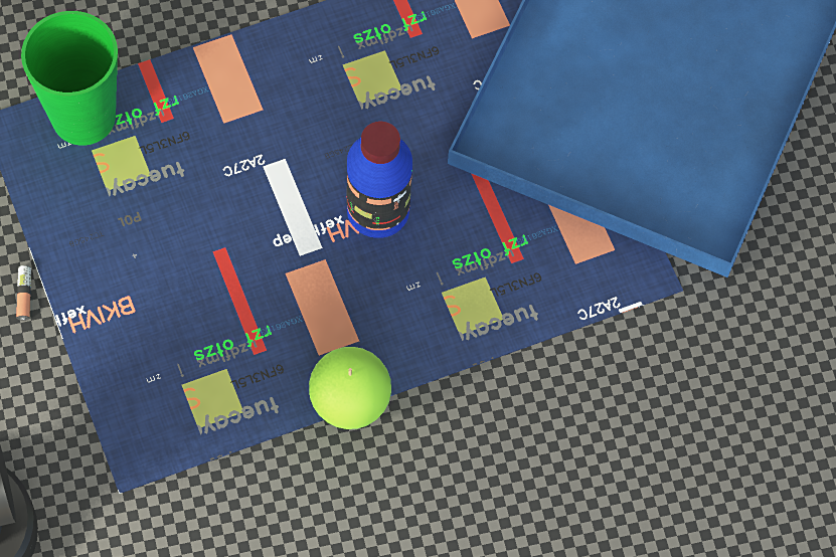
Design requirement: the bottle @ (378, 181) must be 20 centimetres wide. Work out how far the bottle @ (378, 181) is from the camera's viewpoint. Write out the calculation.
Real span ≈ 4.9 cm
Edge pixels: (347, 179), (410, 179)
Span in the image = 410 - 347 = 63 px
Focal length ≈ 2310 px
Distance from the camera = focal length × real span / span in the image = 2310 × 4.9 / 63 = 179.7 cm
